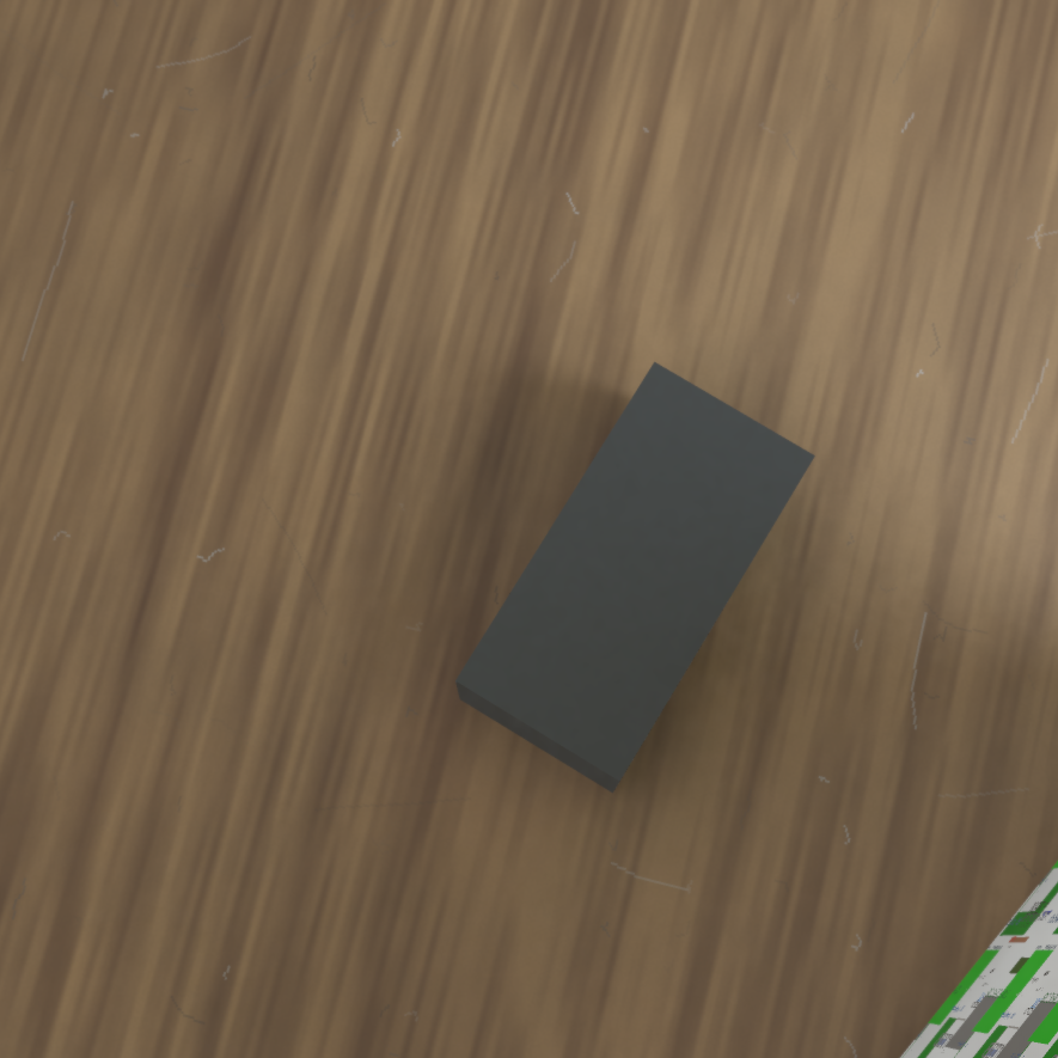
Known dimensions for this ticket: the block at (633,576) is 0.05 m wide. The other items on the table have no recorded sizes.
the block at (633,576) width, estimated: 0.05 m.
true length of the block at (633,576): 0.1 m.
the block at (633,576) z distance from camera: 0.53 m.
